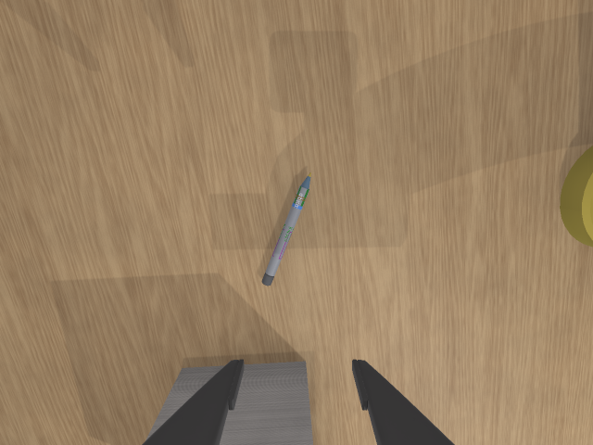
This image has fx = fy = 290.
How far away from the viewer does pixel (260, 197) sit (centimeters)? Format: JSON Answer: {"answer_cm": 21.3}
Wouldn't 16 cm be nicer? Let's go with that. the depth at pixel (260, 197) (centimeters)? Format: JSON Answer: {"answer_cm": 21.3}
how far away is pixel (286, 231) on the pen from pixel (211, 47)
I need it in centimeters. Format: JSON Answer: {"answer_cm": 13.4}
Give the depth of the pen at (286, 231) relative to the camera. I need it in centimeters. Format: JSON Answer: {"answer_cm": 21.1}
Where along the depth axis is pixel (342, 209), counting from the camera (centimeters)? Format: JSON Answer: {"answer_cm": 21.7}
